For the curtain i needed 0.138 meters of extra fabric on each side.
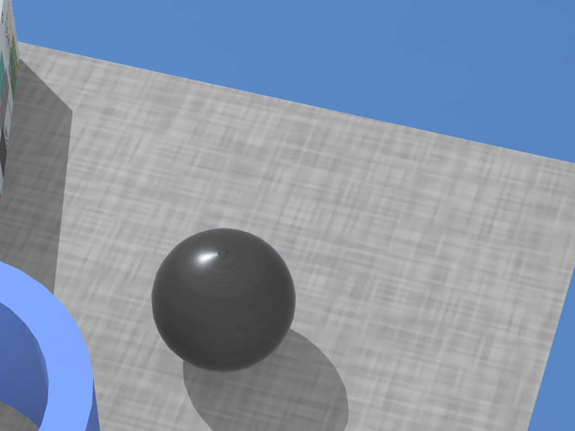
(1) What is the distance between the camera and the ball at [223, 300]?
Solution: approx. 0.553 meters
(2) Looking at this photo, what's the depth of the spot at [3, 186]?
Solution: approx. 0.628 meters
